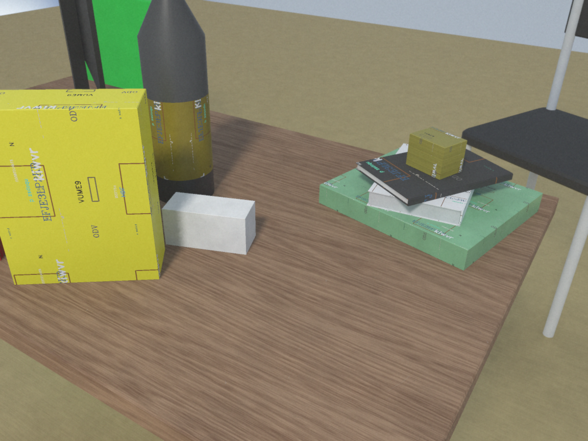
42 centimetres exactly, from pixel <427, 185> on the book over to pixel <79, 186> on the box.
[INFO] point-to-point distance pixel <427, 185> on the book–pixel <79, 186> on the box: 42 centimetres
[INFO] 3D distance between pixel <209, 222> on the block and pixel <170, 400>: 24.1 centimetres
